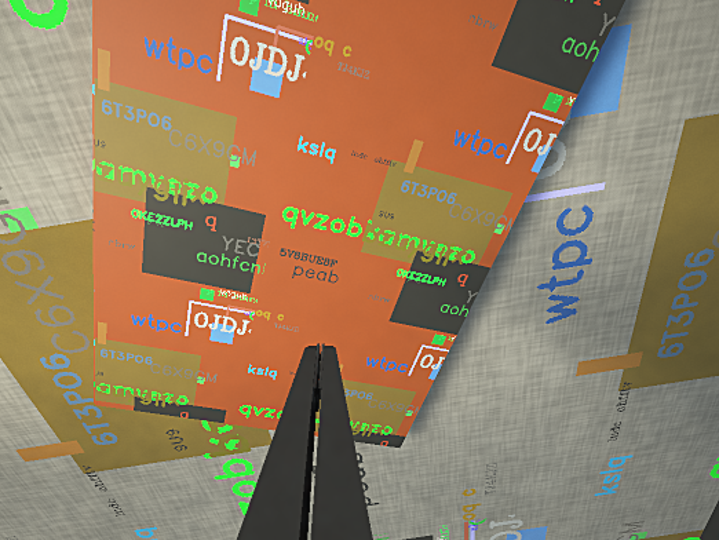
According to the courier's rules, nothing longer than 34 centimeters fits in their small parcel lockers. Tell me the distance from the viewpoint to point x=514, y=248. 20.4 centimeters
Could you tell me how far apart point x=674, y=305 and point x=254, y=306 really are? 21.9 centimeters
